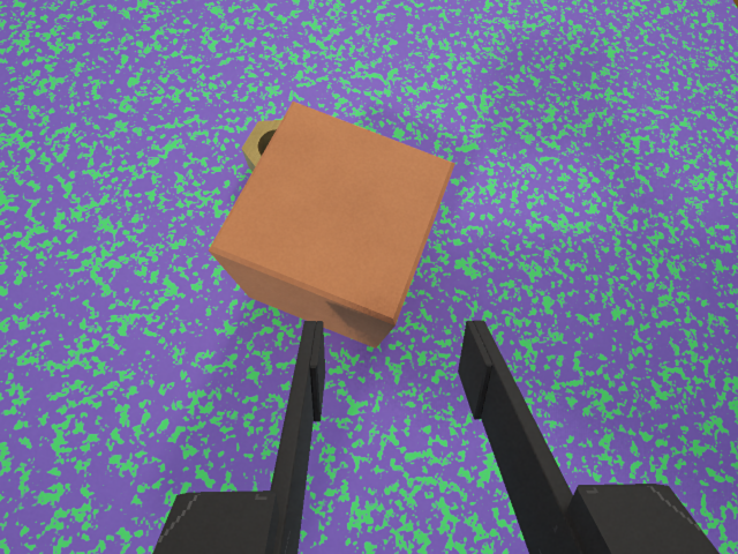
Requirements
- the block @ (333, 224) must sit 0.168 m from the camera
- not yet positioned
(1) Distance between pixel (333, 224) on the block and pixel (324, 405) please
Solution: approx 0.073 m
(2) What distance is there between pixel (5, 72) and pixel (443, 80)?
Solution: It comes to 0.203 m.
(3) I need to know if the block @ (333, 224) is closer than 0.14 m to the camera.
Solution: yes
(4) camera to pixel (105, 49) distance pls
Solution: Depth: 0.183 m.
